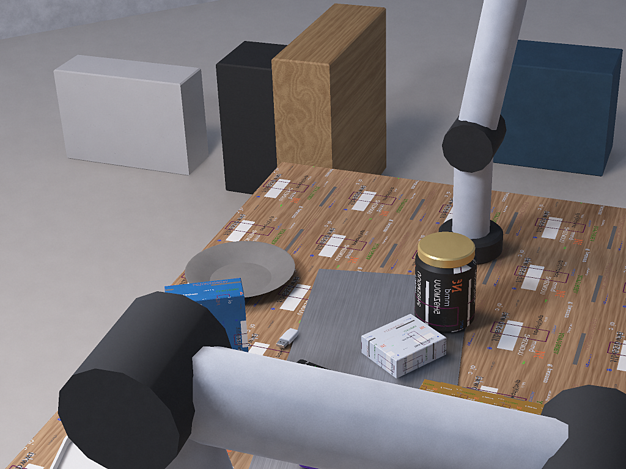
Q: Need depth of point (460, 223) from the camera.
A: 1641 mm
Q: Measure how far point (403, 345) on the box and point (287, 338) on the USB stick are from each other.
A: 160 mm
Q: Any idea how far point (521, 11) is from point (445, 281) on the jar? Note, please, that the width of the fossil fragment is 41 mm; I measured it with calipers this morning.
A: 370 mm
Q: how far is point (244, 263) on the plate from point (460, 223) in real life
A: 324 mm
